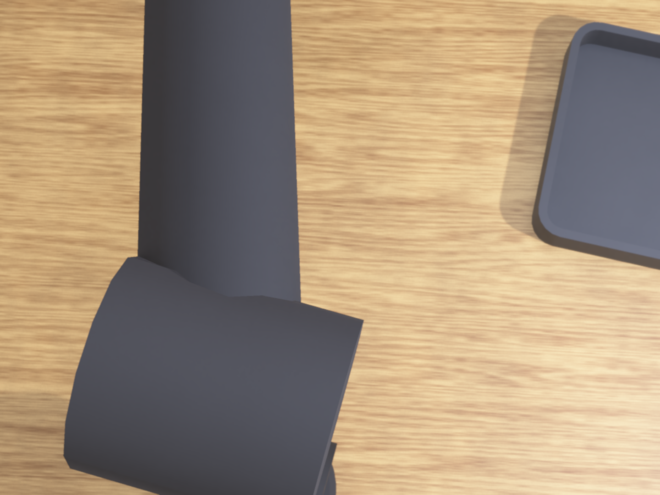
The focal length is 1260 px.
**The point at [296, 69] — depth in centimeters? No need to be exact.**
87cm

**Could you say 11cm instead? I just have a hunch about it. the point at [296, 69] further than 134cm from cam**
No

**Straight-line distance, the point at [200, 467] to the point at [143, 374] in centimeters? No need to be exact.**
3cm

